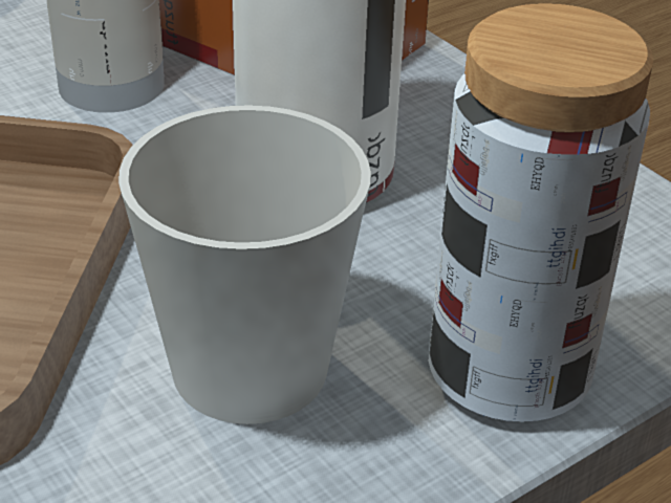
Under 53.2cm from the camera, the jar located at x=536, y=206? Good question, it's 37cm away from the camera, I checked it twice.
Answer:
yes
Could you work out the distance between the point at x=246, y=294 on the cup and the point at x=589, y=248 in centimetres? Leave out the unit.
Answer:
10.8
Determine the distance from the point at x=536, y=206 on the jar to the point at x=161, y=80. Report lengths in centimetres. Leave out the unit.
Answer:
28.2
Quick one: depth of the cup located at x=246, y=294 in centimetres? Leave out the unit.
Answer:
38.1
